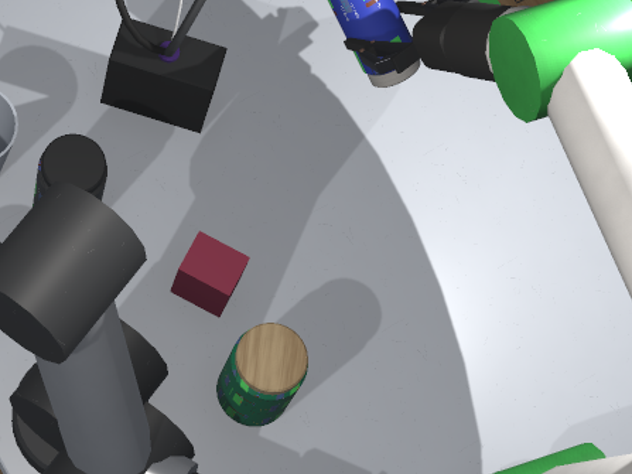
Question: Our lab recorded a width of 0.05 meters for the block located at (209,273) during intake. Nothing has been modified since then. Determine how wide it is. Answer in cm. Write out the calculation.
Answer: Actual size = 5.0 cm (your figure)
No estimate is needed, so the answer is 5.0 cm.
